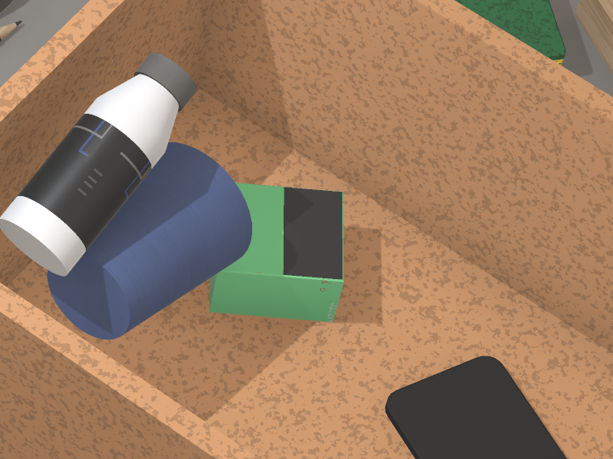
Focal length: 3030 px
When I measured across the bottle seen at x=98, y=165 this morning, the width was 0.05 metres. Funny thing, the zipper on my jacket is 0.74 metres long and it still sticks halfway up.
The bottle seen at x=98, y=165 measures 0.05 metres across.
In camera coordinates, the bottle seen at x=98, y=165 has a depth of 1.72 metres.
